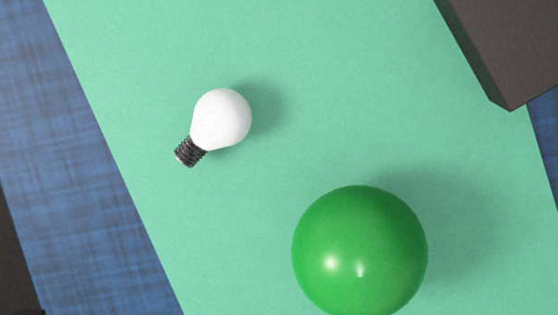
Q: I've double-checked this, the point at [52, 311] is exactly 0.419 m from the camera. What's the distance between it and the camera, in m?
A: 0.419 m
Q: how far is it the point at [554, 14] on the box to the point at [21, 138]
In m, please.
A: Approximately 0.315 m
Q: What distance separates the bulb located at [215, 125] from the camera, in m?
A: Approximately 0.341 m
